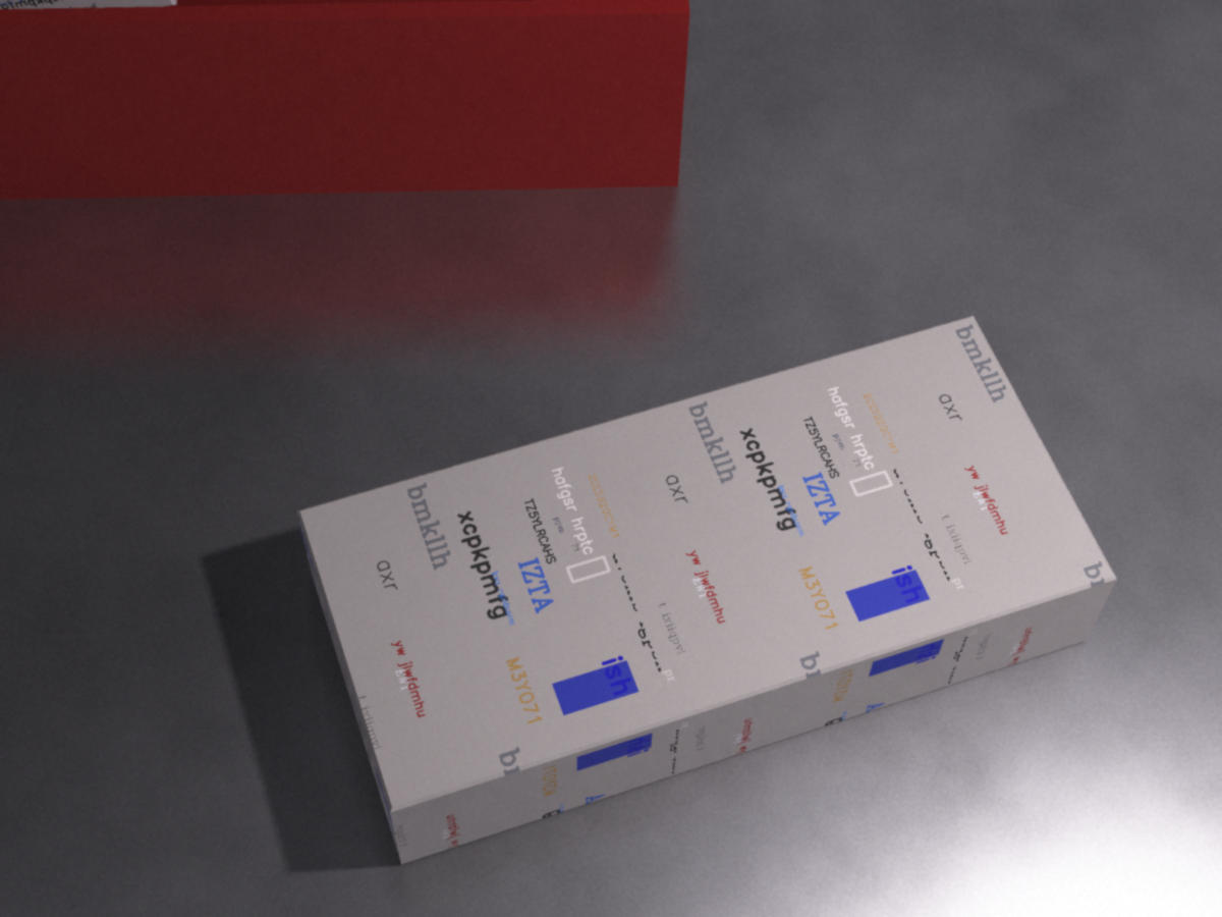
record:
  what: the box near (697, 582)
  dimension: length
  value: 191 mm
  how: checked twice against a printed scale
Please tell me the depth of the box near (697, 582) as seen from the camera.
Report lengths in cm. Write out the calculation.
True size ≈ 19.1 cm (from the question)
Endpoints: (347, 688), (1056, 468)
Apparent size = √((1056 − 347)² + (688 − 468)²) = 742 px
Focal length ≈ 1970 px
Depth = focal length × true size ÷ apparent size = 1970 × 19.1 ÷ 742 = 50.7 cm
